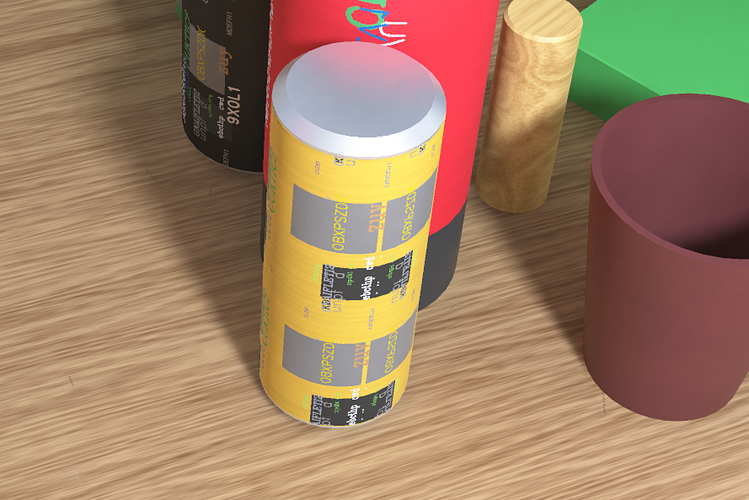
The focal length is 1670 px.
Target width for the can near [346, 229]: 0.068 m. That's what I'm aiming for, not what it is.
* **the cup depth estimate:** 0.602 m
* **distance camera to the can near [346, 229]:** 0.508 m
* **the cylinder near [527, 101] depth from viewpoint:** 0.623 m
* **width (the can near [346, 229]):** 0.052 m
